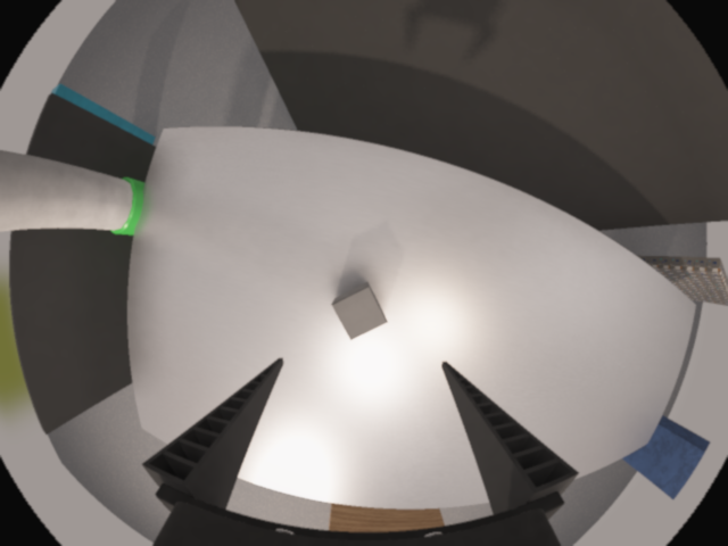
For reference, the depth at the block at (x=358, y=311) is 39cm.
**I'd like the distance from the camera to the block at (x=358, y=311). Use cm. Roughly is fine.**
The distance between the lens and the block at (x=358, y=311) is 39cm.

